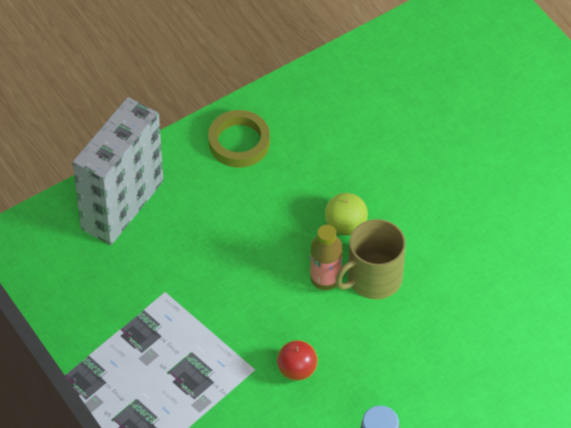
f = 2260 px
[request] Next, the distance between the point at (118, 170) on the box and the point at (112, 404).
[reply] 1.2 ft
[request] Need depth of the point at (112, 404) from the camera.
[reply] 11.8 ft
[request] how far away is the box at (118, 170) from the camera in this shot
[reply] 12 ft
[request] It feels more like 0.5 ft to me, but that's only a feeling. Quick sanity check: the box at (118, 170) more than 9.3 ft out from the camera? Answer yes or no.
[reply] Yes
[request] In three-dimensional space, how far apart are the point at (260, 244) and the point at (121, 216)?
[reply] 0.8 ft
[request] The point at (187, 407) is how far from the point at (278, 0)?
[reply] 5.4 ft
